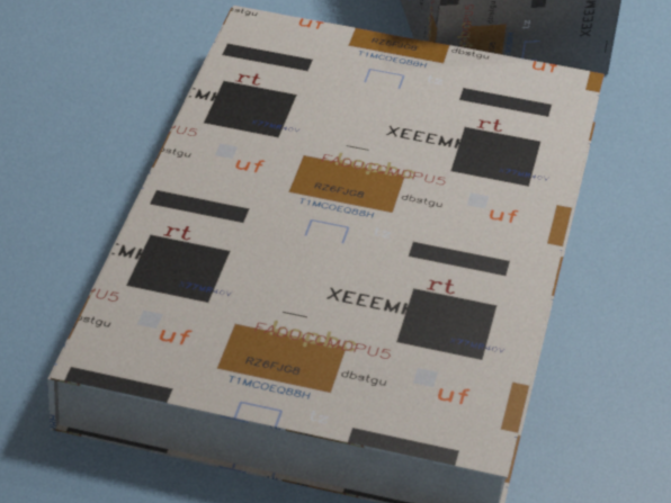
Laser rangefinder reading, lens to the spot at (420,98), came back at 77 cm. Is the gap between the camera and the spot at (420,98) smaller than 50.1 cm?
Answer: no
